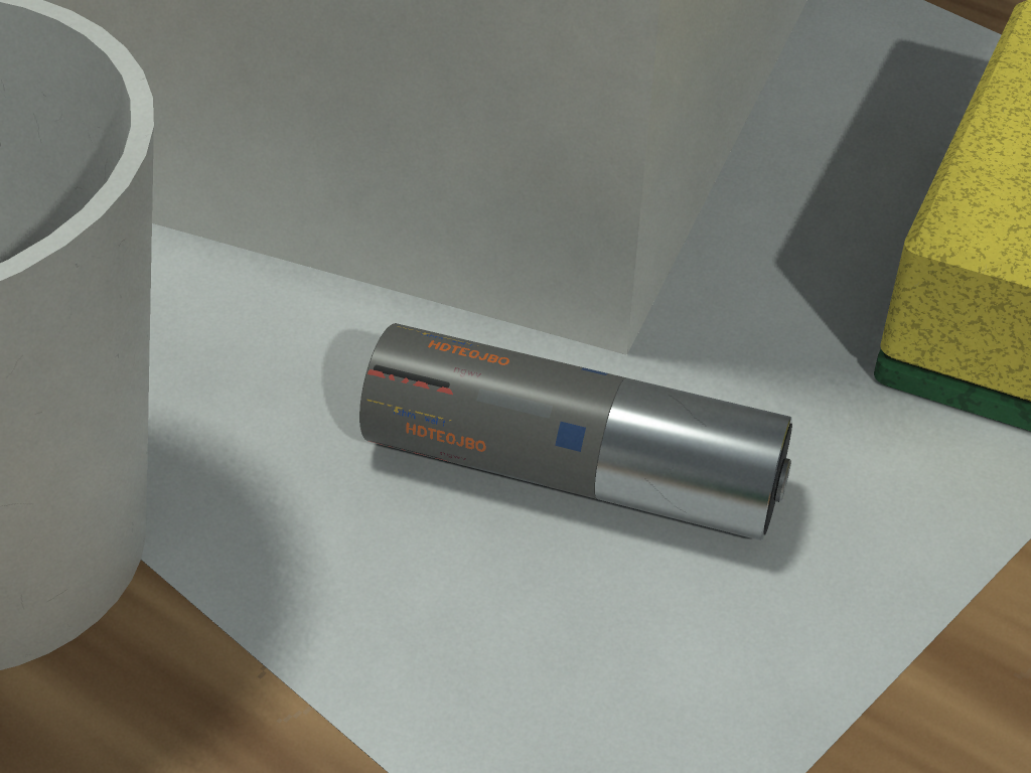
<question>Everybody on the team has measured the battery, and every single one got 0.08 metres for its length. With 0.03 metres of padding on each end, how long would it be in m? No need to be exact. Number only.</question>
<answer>0.14</answer>
